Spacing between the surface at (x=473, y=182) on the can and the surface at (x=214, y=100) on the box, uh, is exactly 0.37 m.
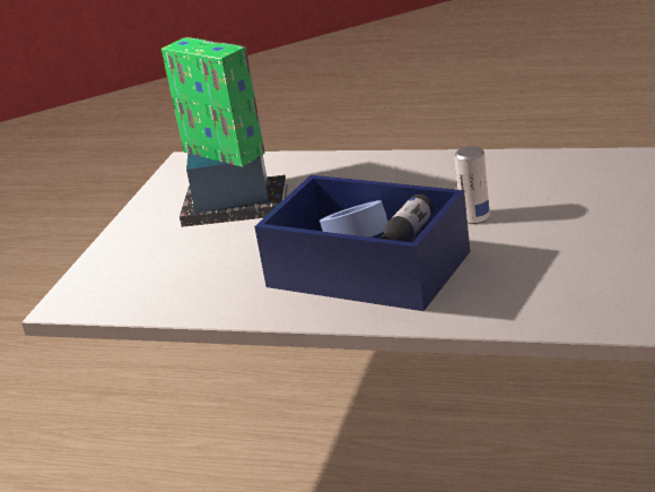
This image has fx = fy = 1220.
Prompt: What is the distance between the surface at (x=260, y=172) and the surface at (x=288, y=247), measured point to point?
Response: approx. 0.24 m

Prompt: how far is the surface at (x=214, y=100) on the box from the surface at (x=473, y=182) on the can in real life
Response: 0.37 m

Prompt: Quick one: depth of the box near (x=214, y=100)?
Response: approx. 1.65 m

